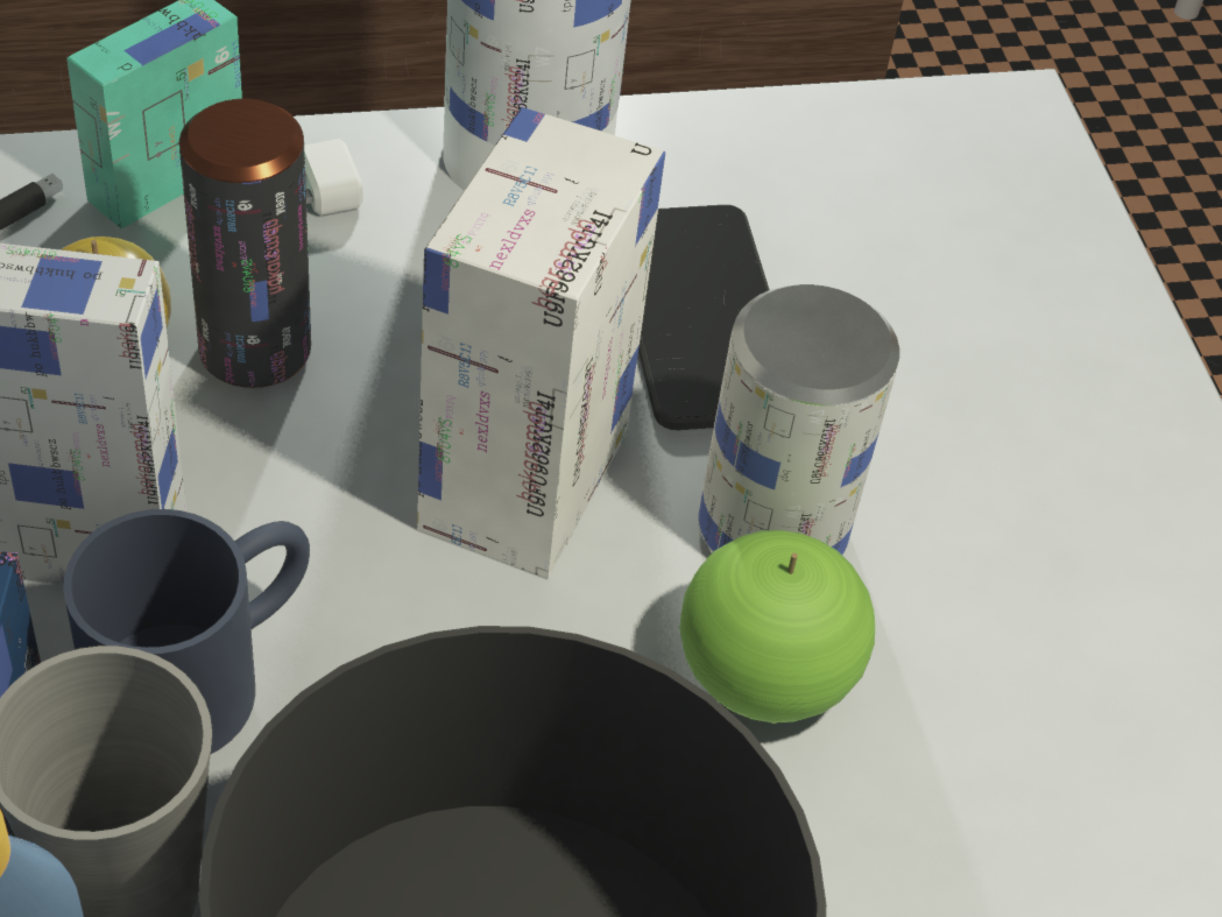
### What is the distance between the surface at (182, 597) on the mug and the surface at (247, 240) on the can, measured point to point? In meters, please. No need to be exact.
0.16m

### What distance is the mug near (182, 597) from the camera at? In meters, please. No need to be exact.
0.84m

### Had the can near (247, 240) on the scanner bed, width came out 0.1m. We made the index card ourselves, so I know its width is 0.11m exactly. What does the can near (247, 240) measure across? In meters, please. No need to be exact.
0.1m

